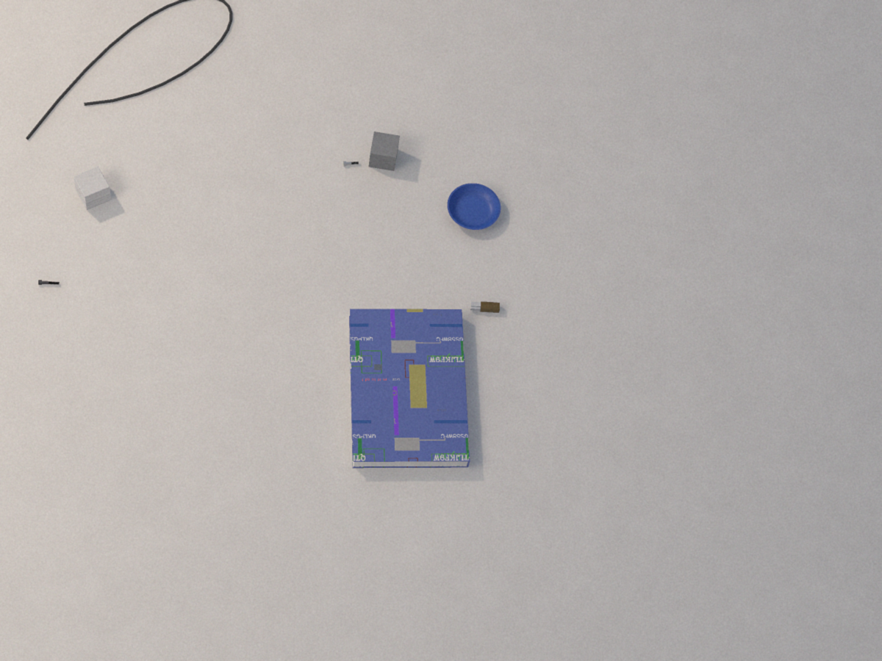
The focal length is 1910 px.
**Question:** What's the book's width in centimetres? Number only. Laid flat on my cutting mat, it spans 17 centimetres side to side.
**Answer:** 17

